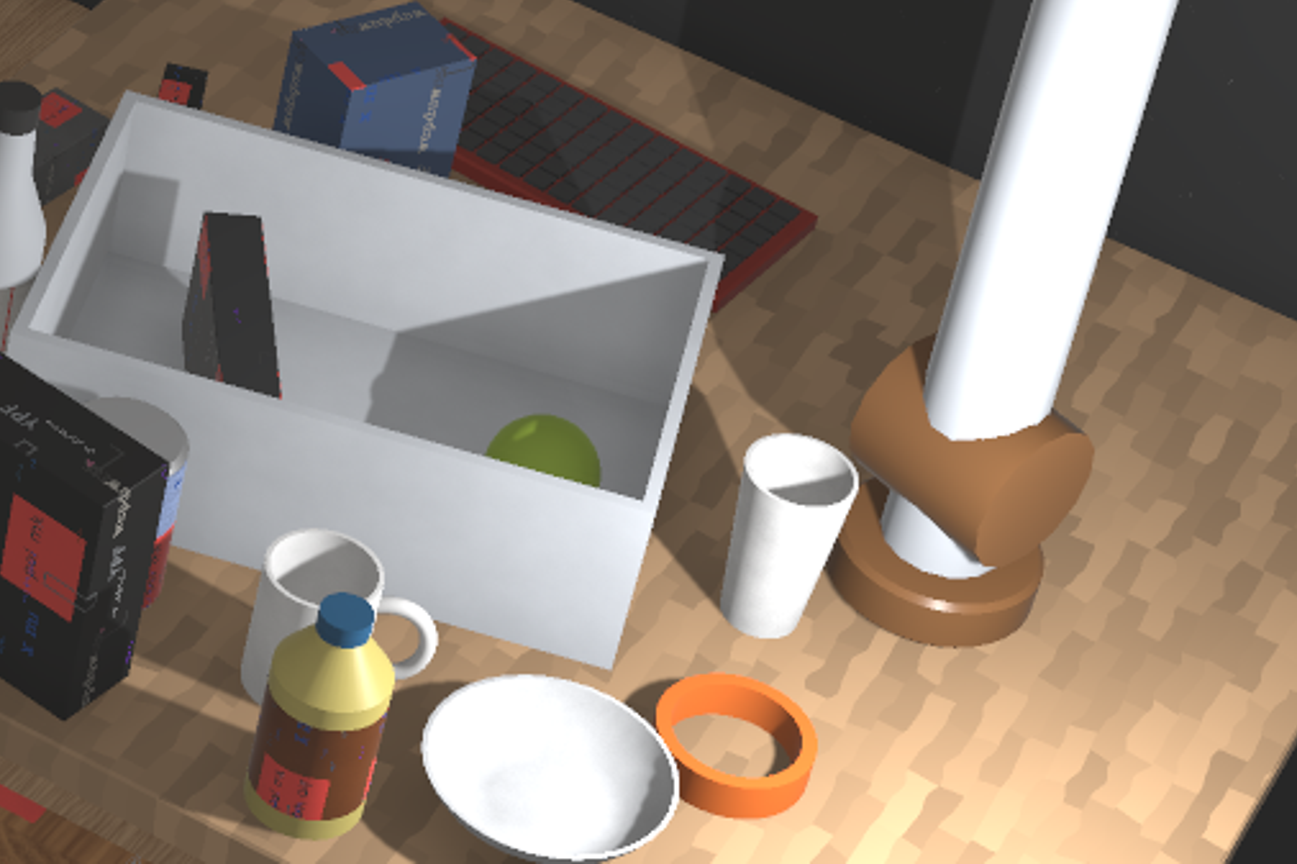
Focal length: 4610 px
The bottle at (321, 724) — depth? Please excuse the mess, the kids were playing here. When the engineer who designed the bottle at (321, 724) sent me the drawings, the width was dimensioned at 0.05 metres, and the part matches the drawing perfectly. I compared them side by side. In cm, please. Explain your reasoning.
Physical size ~ 5.0 cm (from the question)
Edge pixels: (262, 701), (382, 729)
Size in the image = sqrt((382 - 262)**2 + (729 - 701)**2) = 123 px
Depth = focal length * physical size / size in the image = 4610 * 5.0 / 123 = 187.4 cm
